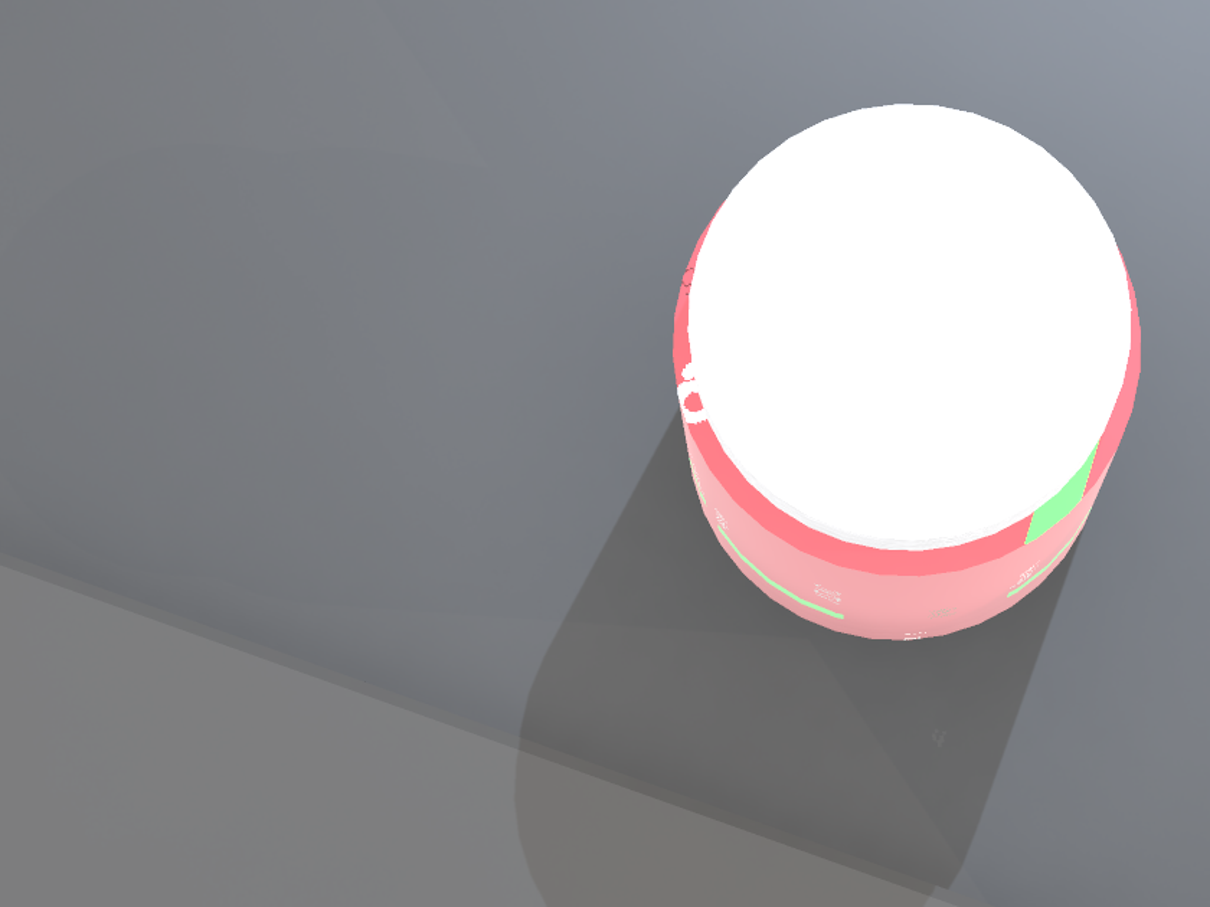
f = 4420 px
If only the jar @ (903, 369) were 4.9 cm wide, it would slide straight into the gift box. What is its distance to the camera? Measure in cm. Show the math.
Real size ~ 6.5 cm
Endpoints: (682, 277), (1111, 461)
Size in the image = sqrt((1111 - 682)**2 + (461 - 277)**2) = 467 px
Distance from the camera = focal length * real size / size in the image = 4420 * 6.5 / 467 = 61.5 cm
